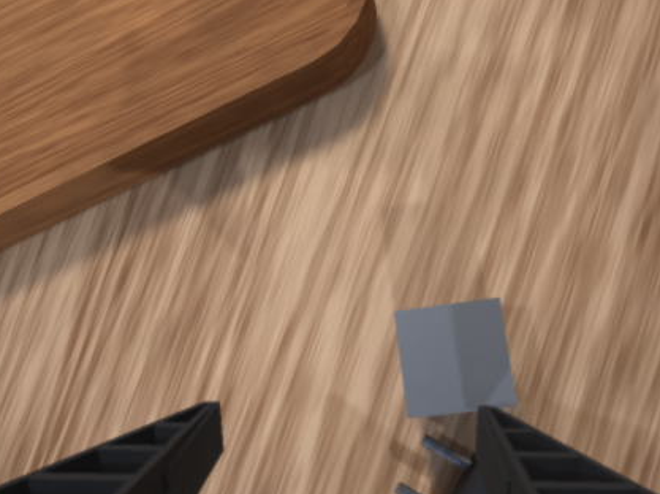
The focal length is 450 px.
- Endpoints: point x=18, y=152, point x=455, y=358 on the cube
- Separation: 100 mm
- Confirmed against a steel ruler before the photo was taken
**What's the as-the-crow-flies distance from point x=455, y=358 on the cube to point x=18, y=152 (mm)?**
100 mm

